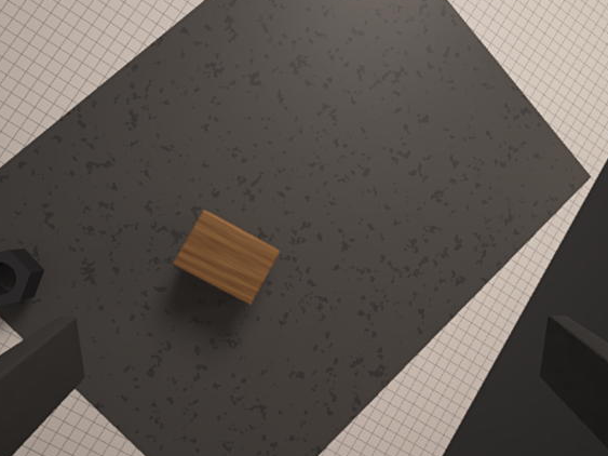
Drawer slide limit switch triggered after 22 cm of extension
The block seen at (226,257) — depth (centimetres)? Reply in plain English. The depth is 24.5 cm.
